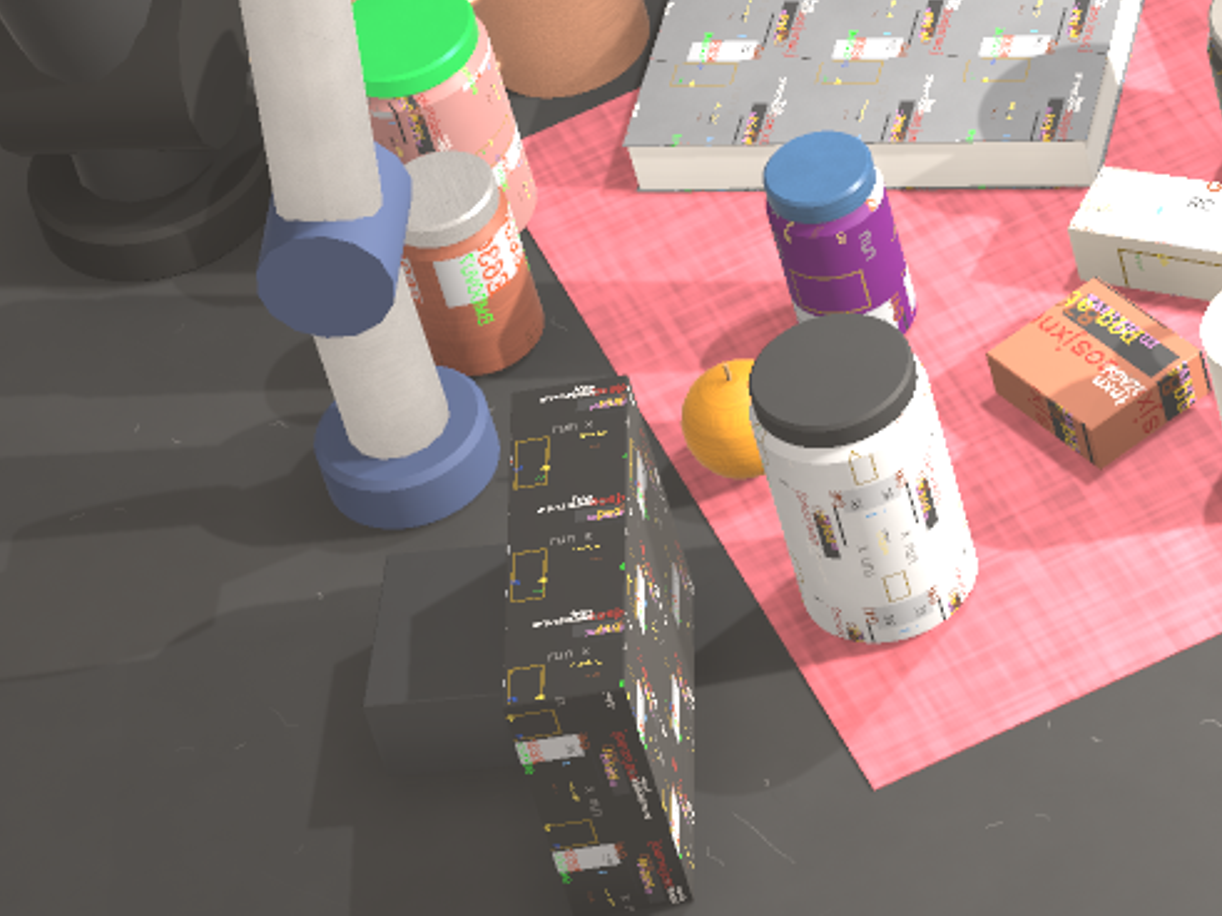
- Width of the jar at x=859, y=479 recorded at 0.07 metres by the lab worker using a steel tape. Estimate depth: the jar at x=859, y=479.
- about 2.7 metres
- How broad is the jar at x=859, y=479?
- 0.07 metres
